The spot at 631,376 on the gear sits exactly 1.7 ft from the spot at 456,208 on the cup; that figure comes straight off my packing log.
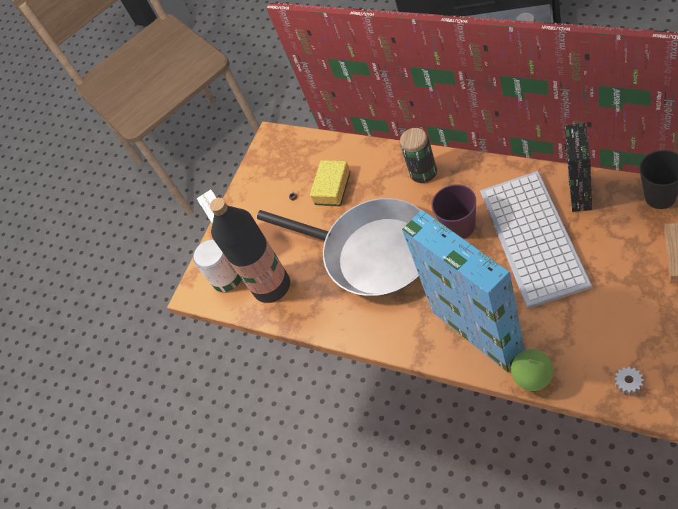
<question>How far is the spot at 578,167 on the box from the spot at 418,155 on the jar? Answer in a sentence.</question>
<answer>A string stretched from the spot at 578,167 on the box to the spot at 418,155 on the jar would measure 1.2 ft.</answer>
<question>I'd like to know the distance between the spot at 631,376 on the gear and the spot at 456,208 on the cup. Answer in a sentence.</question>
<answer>In the real scene, the spot at 631,376 on the gear and the spot at 456,208 on the cup are separated by 1.7 ft, point to point.</answer>
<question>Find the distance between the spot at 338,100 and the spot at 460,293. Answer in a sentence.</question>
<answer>Between the spot at 338,100 and the spot at 460,293, the distance is 3.3 ft.</answer>
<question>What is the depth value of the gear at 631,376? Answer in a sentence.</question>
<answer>The range from the camera to the gear at 631,376 is 5.1 ft.</answer>
